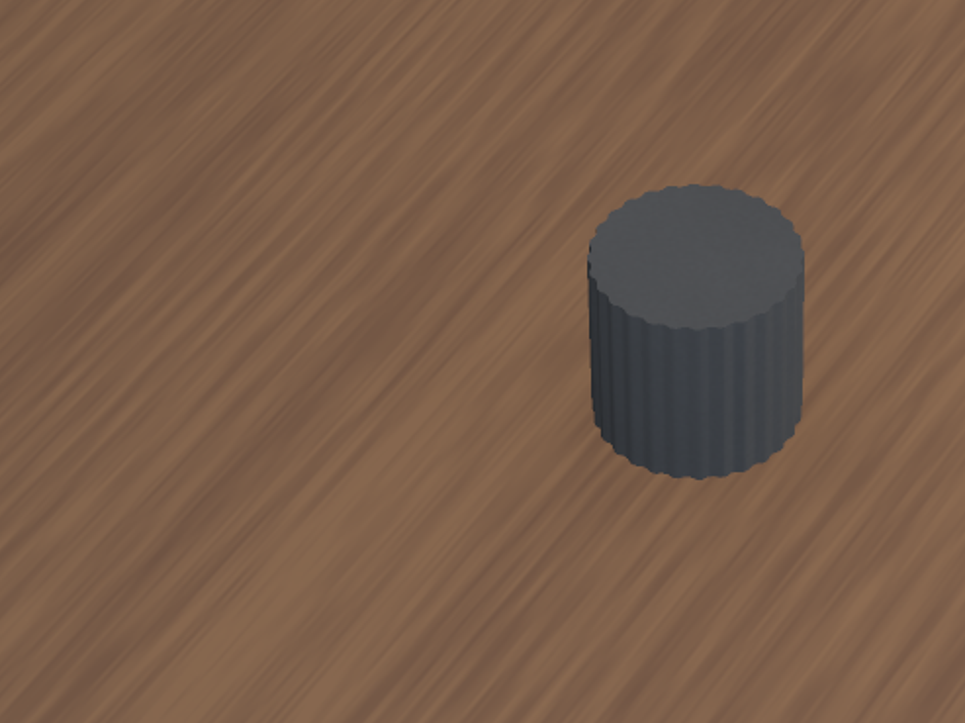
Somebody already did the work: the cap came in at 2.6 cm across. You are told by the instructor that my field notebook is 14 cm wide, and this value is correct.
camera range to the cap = 53.8 cm
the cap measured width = 2.6 cm
